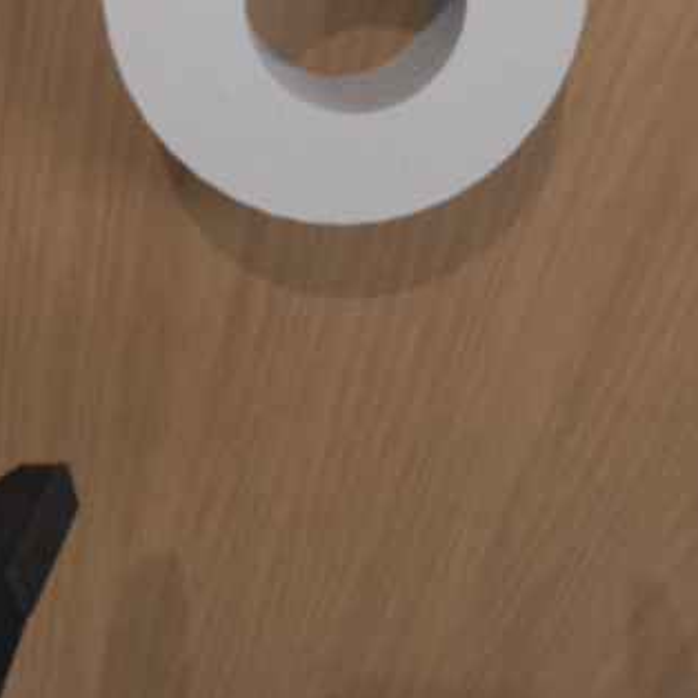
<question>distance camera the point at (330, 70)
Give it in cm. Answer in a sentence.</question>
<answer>Relative to the camera, the point at (330, 70) sits at a depth of 14 centimeters.</answer>
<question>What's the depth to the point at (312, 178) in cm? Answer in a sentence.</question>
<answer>The point at (312, 178) sits 13.1 centimeters from the camera.</answer>
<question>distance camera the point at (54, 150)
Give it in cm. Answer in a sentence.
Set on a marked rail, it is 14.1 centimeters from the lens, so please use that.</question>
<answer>In camera coordinates, the point at (54, 150) has a depth of 14.1 centimeters.</answer>
